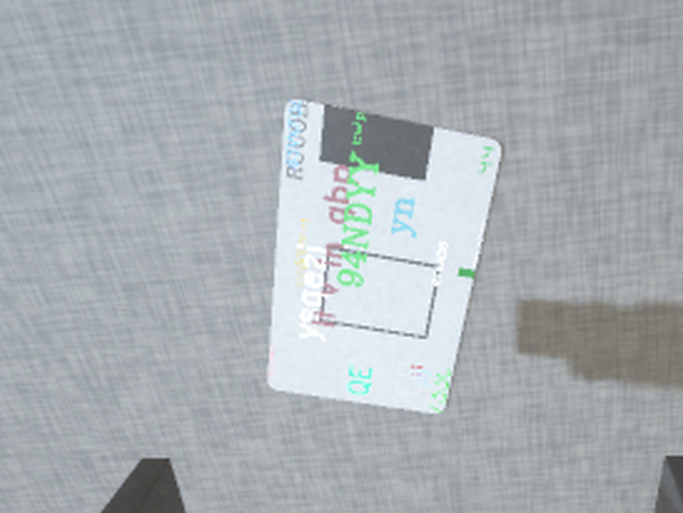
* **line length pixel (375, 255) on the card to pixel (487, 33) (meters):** 0.063
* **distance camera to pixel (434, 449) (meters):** 0.203
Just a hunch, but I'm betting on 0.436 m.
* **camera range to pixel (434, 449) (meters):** 0.203
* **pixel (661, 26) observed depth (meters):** 0.147
